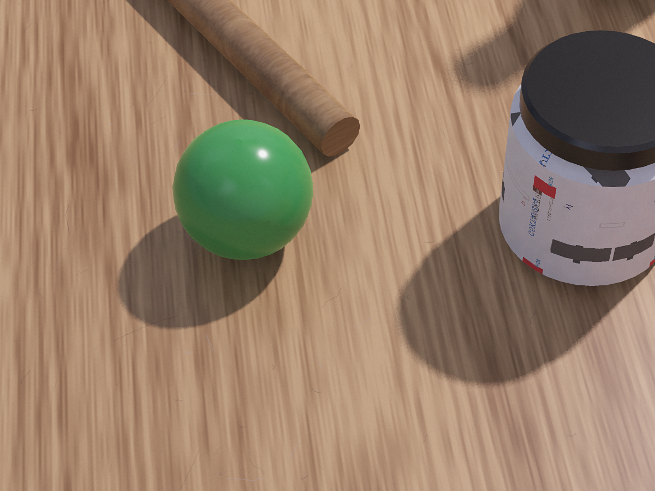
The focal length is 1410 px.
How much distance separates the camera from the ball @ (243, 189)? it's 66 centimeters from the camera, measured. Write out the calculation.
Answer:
Distance from the camera ≈ 66.0 cm, as given
So the depth is 66.0 cm.
